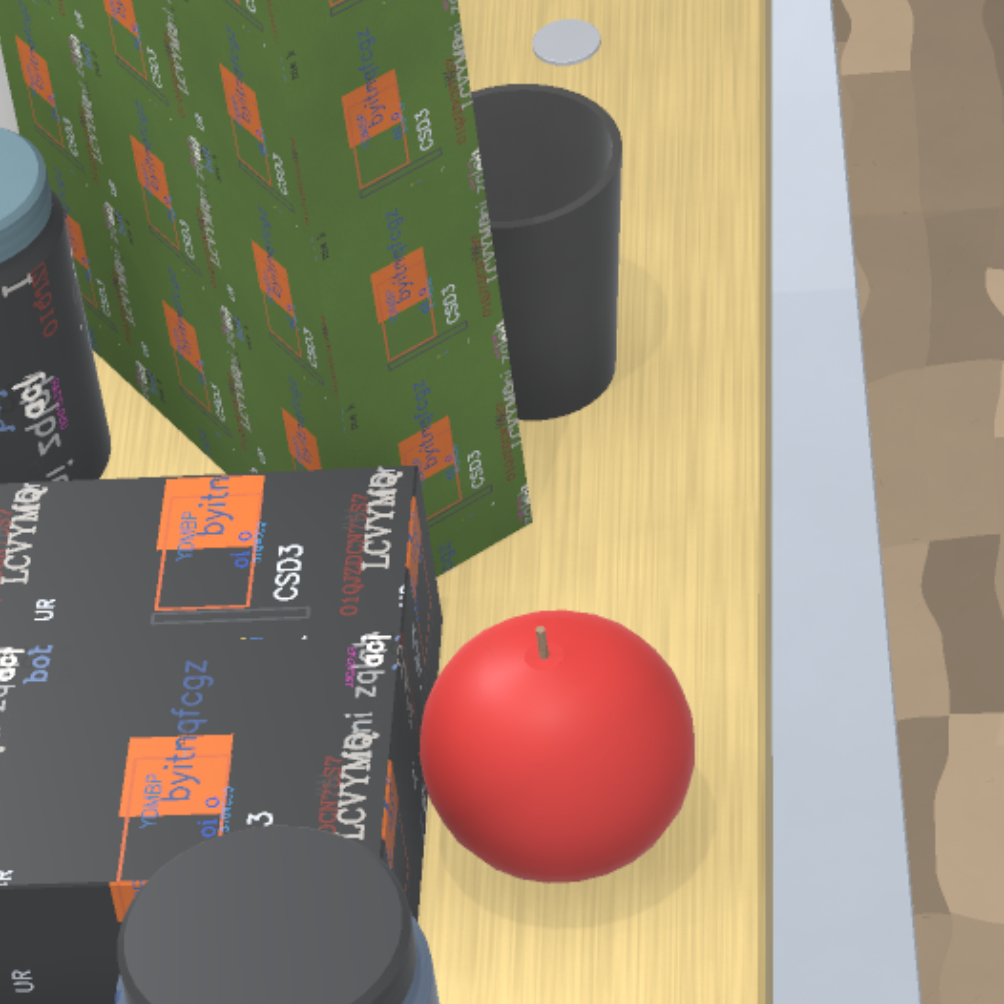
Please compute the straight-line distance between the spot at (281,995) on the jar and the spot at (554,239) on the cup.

About 0.35 metres.

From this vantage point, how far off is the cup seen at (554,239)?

Roughly 1.6 metres.

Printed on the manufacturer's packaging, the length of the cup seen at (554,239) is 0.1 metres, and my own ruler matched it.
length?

0.1 metres end to end.

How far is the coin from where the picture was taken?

The depth is 1.82 metres.

